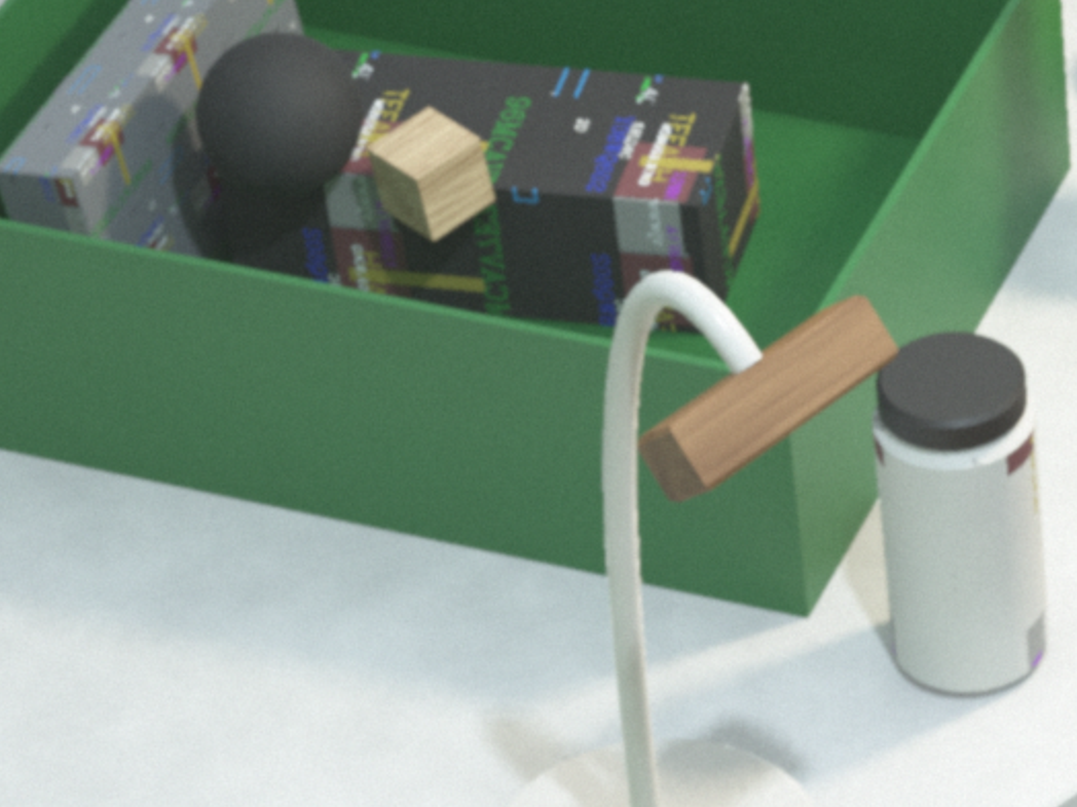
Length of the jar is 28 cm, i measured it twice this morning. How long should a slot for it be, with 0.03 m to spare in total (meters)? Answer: 0.31 m
